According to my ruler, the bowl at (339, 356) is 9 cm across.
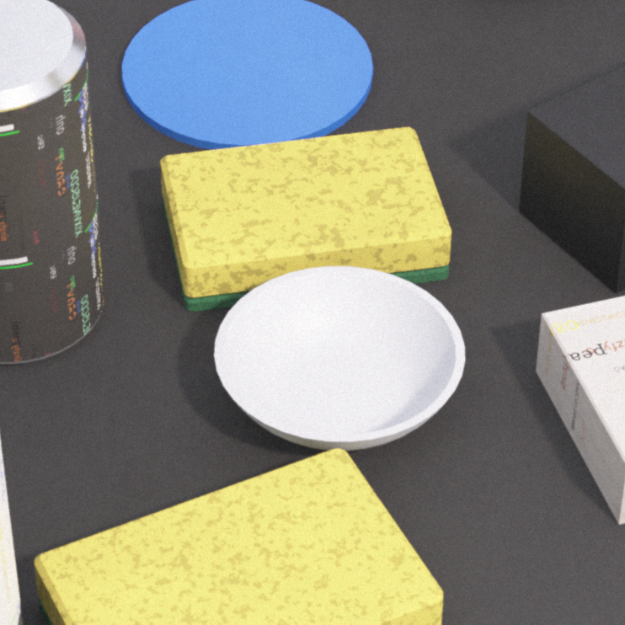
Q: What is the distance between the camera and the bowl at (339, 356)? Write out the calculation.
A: True size = 9.0 cm (from the question)
Opposite edges: (215, 358), (464, 358)
Size in the image = 464 - 215 = 249 px
Focal length ~ 2300 px
Depth = focal length * true size / size in the image = 2300 * 9.0 / 249 = 83.1 cm
